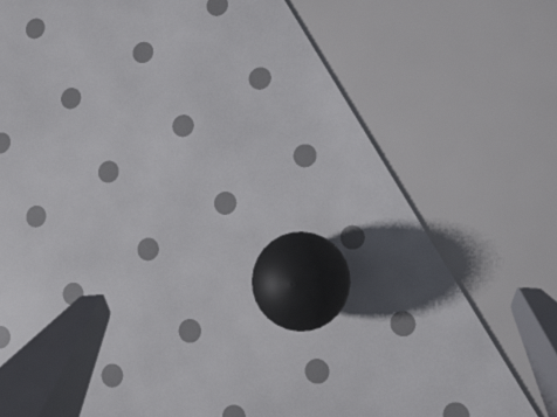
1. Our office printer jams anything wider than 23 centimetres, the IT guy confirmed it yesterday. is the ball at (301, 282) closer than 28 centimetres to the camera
Yes
